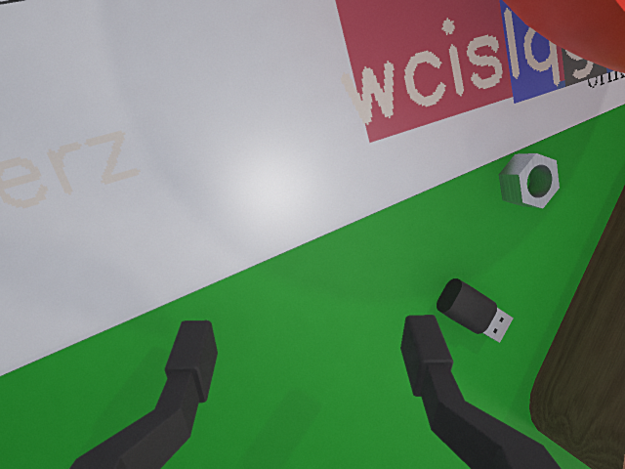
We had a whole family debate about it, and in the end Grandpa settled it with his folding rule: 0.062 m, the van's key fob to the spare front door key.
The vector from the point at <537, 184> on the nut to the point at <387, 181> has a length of 0.067 m.
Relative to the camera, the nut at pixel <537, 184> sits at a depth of 0.158 m.
